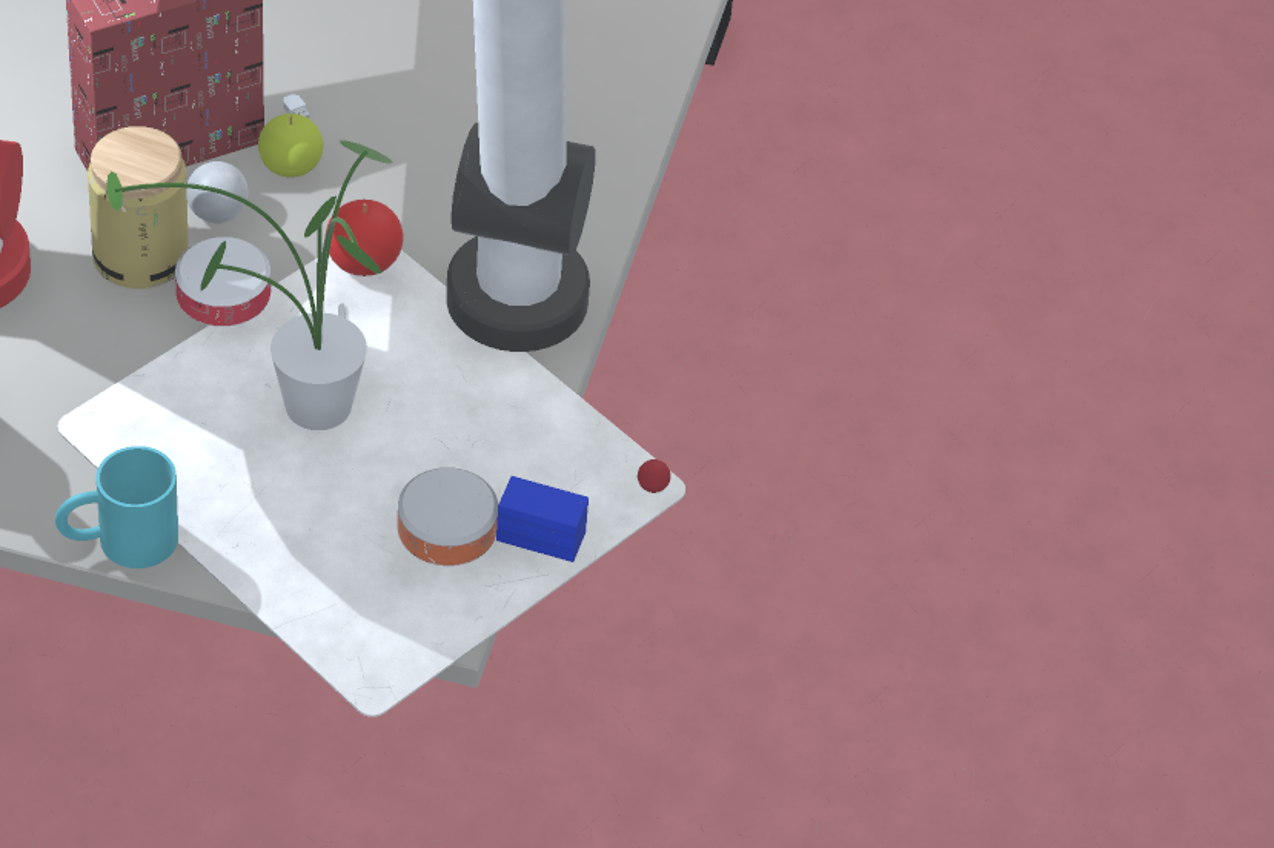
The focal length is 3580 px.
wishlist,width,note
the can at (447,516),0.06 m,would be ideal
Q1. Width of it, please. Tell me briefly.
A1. About 0.08 m.

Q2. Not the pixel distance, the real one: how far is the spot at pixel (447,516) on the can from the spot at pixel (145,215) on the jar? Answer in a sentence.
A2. My estimate is 0.4 m.

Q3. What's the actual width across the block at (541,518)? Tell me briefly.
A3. Around 0.08 m, I'd say.

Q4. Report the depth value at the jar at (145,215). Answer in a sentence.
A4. The jar at (145,215) sits about 3.16 m away.

